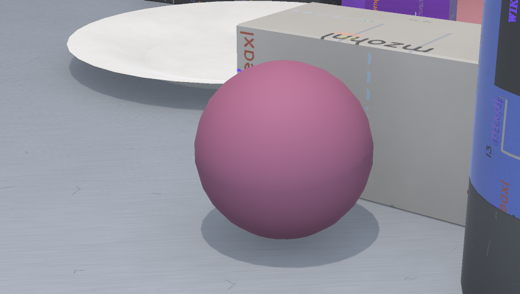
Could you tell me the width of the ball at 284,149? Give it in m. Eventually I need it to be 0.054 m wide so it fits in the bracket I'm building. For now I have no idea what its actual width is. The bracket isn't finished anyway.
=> 0.065 m
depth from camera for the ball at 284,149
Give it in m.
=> 0.299 m
